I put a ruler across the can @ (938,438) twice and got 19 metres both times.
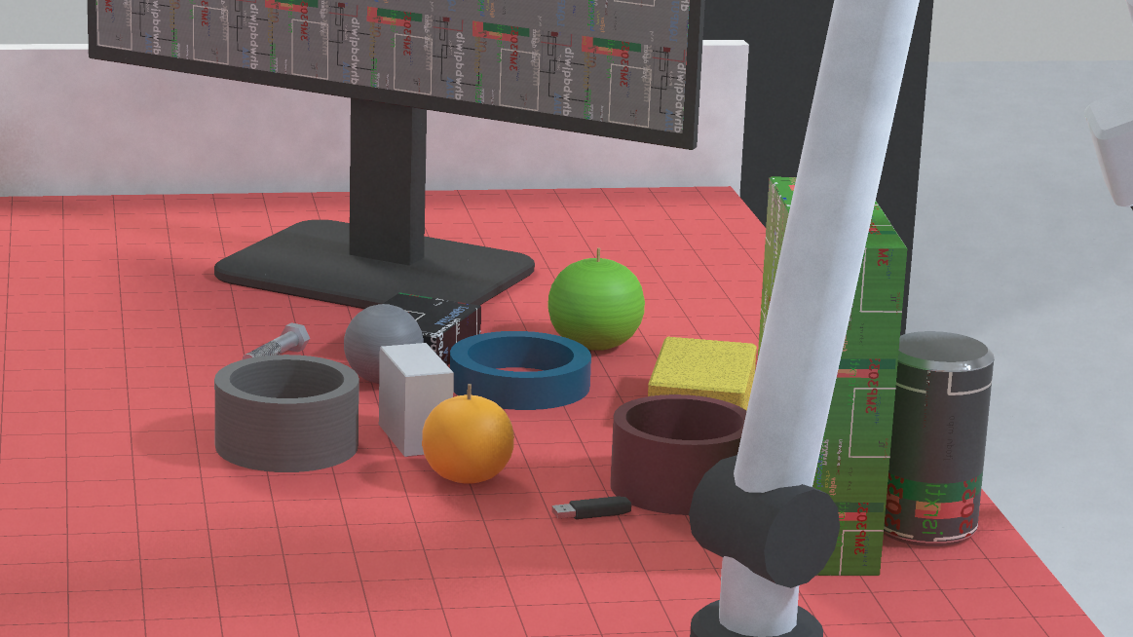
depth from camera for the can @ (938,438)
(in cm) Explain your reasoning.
19 metres can't be right, so I'll go by the picture.
Real span ≈ 5.9 cm
Opposite edges: (891, 435), (985, 443)
Span in pixels = √((985 − 891)² + (443 − 435)²) = 94 px
Focal length ≈ 2750 px
Distance = focal length × real span ÷ span in pixels = 2750 × 5.9 ÷ 94 = 172.6 cm
